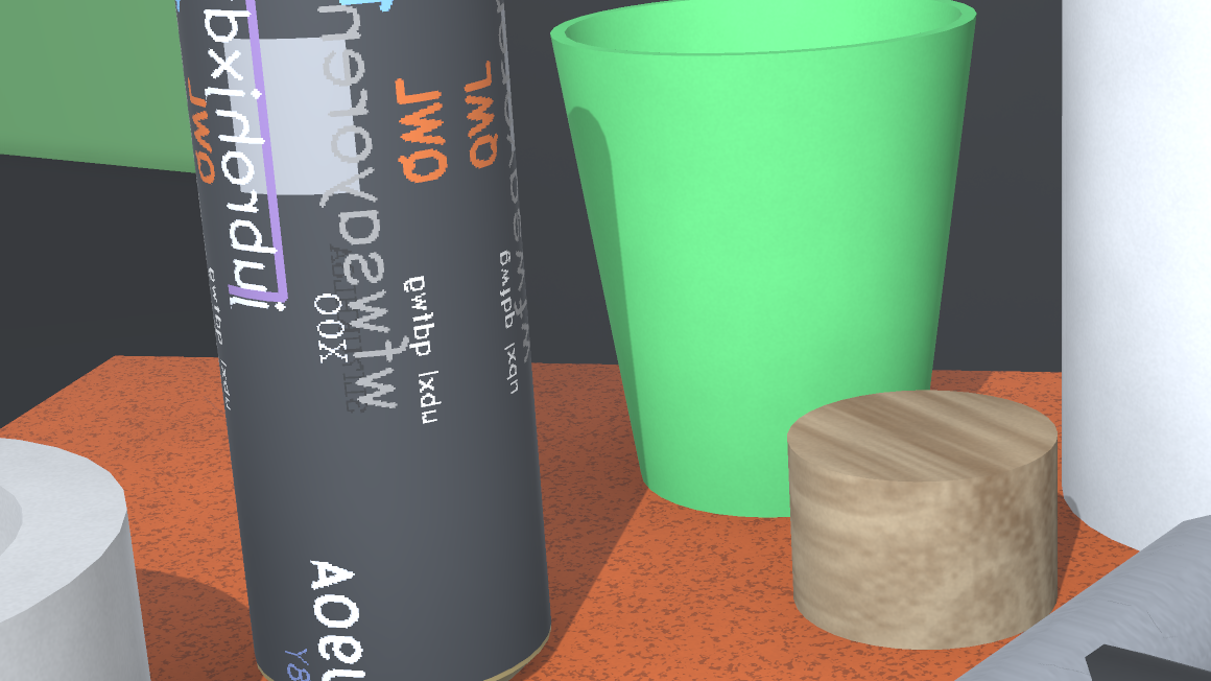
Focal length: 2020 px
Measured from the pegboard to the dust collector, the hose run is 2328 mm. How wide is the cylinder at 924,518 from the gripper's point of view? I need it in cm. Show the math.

Distance ≈ 36.5 cm
Edges: (790, 519), (1057, 519)
Span in the image = 1057 - 790 = 267 px
Real span = distance · span in the image / focal length = 36.5 · 267 / 2020 = 4.8 cm
